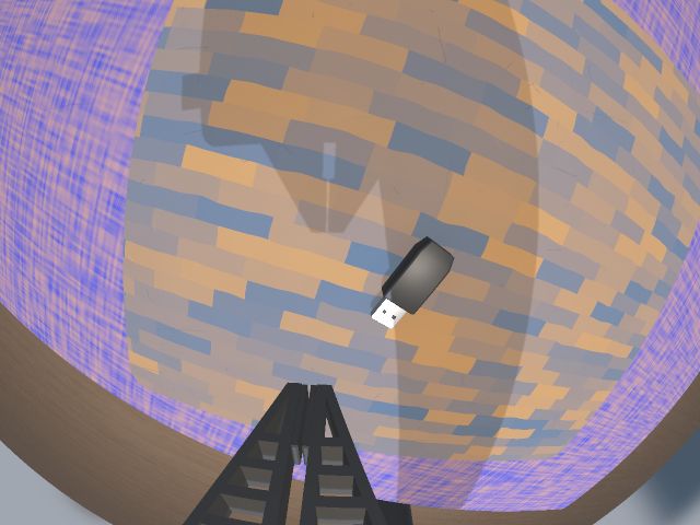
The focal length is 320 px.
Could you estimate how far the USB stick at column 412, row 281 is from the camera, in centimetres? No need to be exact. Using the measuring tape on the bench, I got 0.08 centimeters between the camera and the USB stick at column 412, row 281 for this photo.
About 13 centimeters, going by the photo. Is 0.08 centimeters a typo?
